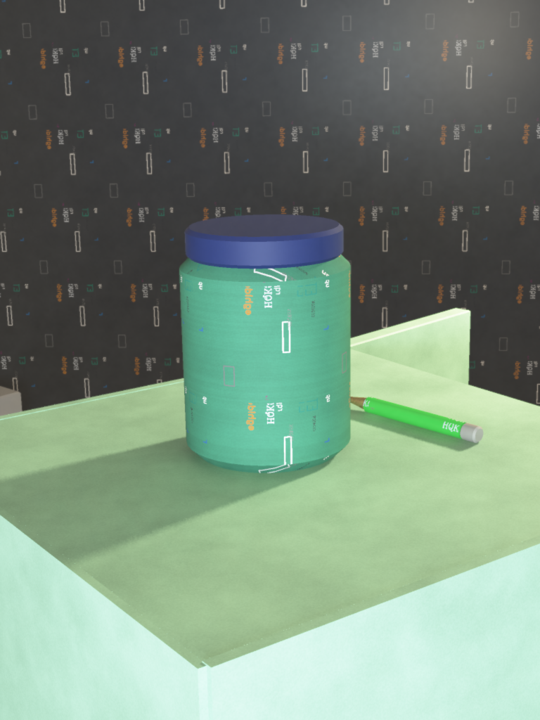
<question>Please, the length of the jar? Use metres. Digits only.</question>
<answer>0.132</answer>
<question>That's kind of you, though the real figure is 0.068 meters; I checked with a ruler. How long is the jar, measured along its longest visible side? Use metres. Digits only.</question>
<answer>0.068</answer>
